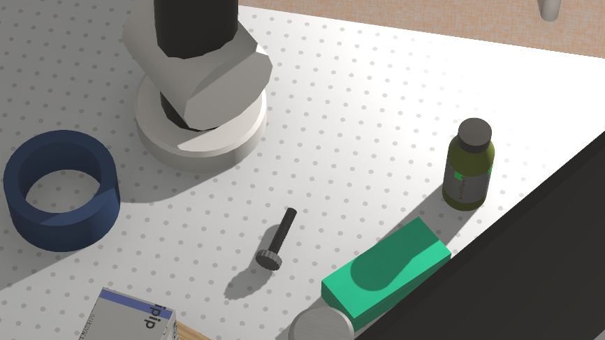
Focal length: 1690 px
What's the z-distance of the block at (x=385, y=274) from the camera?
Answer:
around 59.4 in
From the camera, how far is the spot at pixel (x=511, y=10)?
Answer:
around 106.3 in
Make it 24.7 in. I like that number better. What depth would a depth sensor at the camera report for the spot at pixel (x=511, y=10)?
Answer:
around 106.3 in
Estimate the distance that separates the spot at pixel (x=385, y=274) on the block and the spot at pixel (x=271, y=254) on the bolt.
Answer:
around 4.1 in
